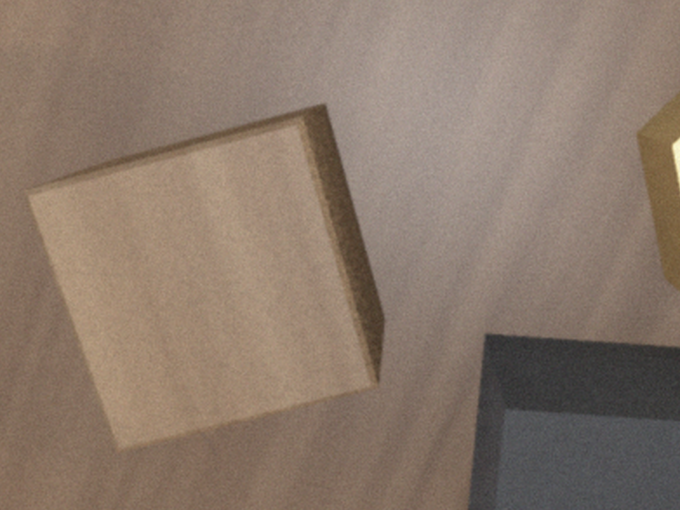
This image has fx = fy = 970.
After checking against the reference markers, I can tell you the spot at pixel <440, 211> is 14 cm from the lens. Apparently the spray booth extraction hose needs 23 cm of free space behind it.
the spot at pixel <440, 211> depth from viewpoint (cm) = 14
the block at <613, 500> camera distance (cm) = 11
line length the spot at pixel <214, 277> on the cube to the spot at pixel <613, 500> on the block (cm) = 5
